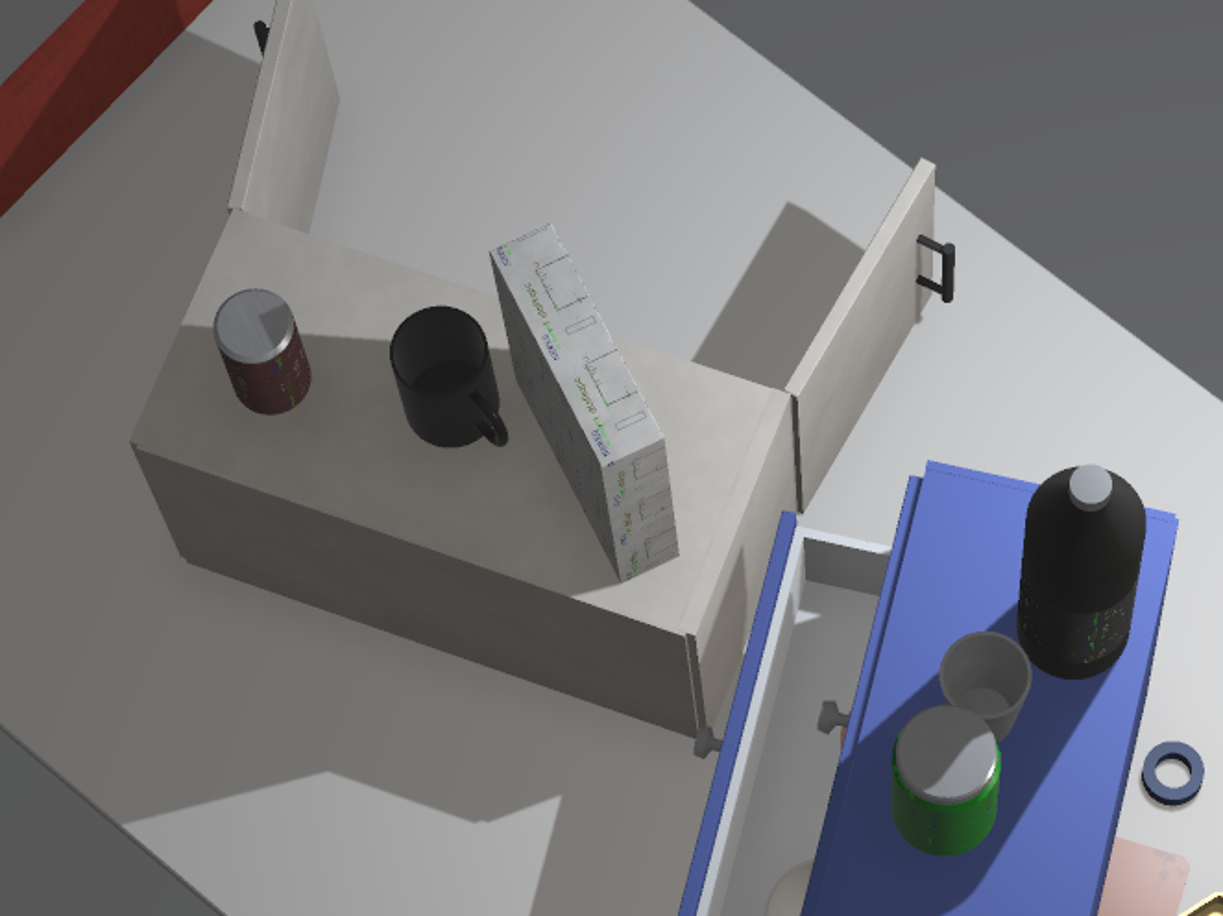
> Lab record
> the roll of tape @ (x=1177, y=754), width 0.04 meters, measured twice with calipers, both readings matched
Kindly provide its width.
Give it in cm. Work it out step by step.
True size ≈ 4.0 cm (your figure)
Answer: 4.0 cm
